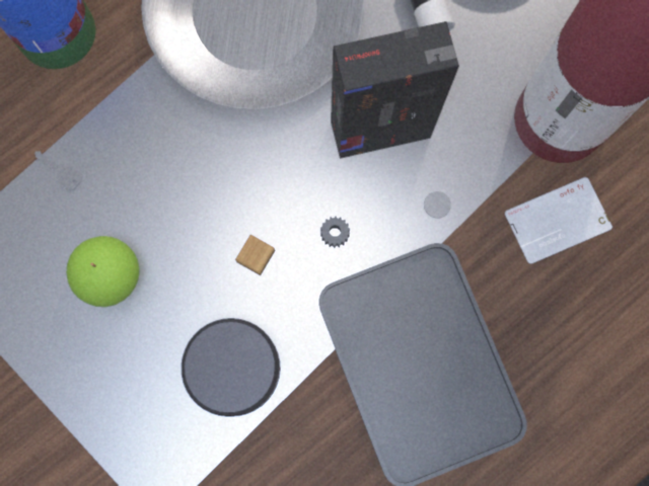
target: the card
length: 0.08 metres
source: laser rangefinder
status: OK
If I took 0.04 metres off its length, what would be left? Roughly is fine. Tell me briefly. That would be 0.04 metres.
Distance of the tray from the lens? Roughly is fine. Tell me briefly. Measured from the camera, the tray is 0.74 metres away.
